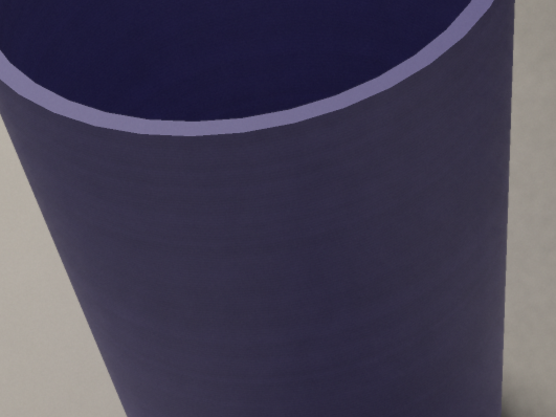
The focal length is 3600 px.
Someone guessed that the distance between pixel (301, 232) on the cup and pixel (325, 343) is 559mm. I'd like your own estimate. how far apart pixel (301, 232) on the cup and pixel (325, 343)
24mm
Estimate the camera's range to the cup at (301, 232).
495mm
